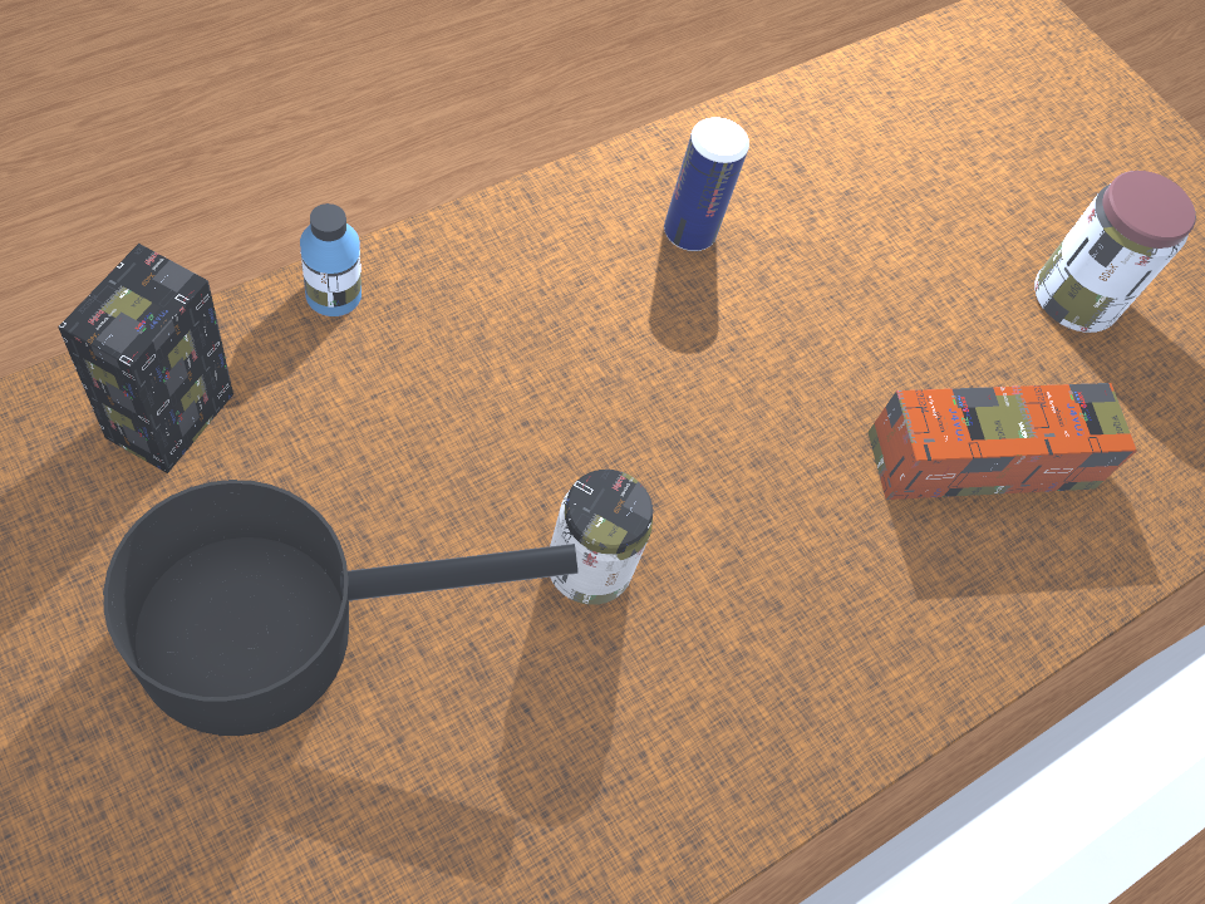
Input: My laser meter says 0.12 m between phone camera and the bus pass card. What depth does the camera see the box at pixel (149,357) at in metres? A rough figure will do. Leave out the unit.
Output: 0.88
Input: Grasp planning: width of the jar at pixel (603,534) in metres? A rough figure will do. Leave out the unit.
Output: 0.07
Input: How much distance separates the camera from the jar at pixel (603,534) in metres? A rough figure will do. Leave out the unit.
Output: 0.9
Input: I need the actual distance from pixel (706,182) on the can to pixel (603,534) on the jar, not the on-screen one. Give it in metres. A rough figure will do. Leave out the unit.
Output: 0.38
